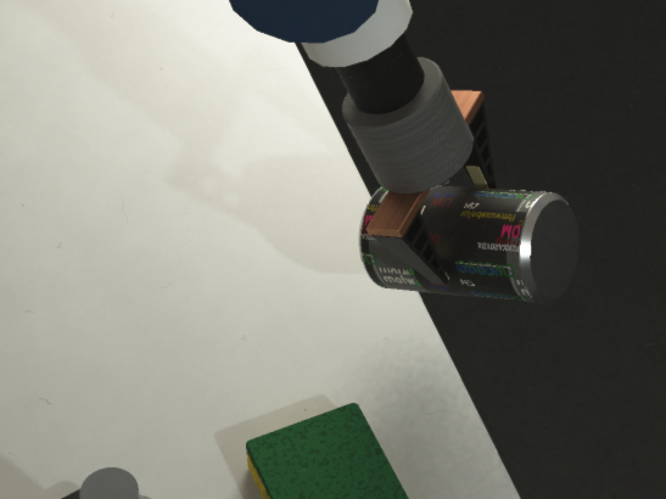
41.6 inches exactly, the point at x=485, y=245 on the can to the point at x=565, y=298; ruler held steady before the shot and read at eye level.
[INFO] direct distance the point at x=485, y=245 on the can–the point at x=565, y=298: 41.6 inches
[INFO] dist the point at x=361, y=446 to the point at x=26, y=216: 9.8 inches
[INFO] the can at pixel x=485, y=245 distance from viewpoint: 34.8 inches
